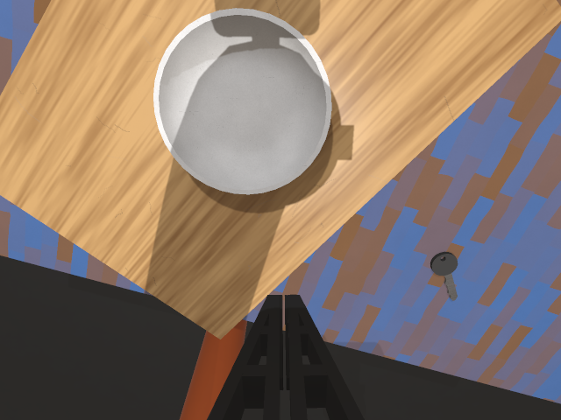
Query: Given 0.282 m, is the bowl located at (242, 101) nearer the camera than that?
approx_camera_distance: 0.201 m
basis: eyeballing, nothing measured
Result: yes
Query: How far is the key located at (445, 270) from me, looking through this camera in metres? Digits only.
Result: 0.25
